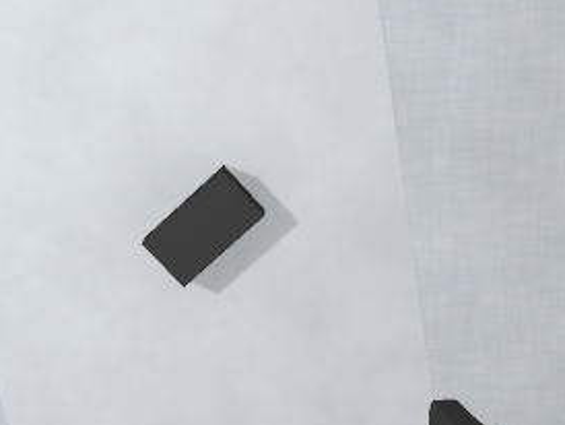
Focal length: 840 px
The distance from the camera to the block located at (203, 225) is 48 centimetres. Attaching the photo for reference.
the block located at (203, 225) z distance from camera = 48 centimetres
